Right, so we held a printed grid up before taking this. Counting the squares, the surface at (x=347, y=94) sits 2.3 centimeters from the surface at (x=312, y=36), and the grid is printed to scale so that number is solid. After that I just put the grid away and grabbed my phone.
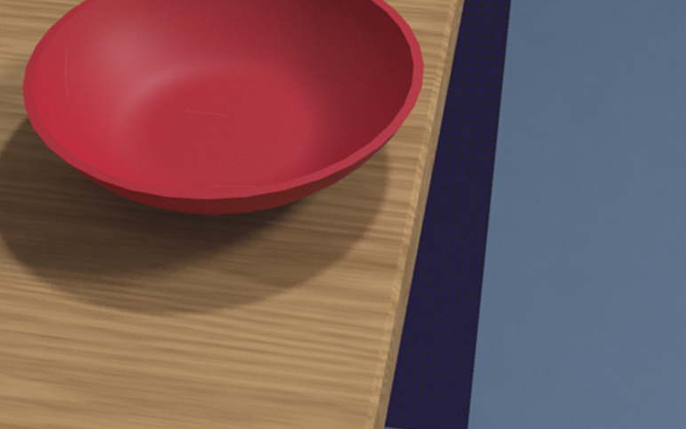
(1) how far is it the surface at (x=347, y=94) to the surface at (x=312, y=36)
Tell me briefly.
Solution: 2.3 centimeters
